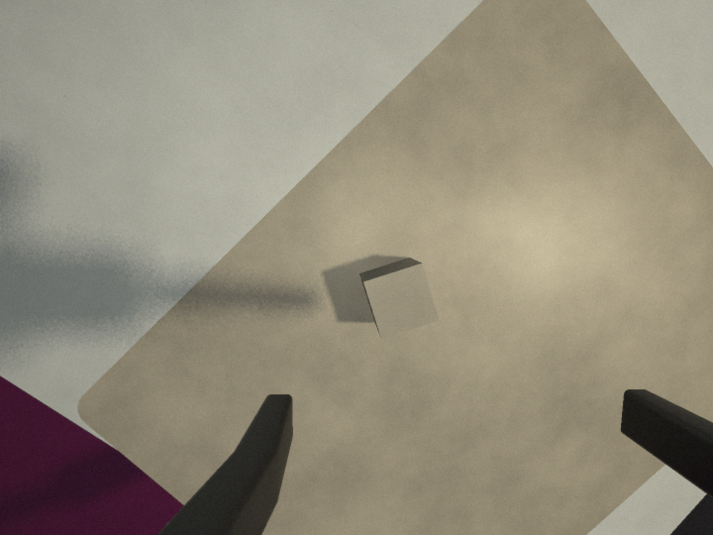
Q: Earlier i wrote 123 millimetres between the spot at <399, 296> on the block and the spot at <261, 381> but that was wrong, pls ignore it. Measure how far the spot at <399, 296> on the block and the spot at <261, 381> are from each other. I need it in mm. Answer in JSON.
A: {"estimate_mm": 115}
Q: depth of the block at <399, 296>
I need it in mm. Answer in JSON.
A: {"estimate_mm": 210}
